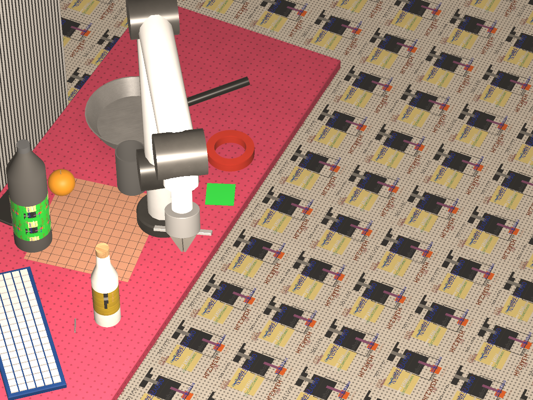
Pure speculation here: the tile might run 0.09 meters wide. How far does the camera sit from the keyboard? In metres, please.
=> 5.21
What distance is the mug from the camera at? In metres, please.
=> 5.46
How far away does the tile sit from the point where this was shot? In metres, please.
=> 5.53
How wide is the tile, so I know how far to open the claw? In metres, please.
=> 0.07
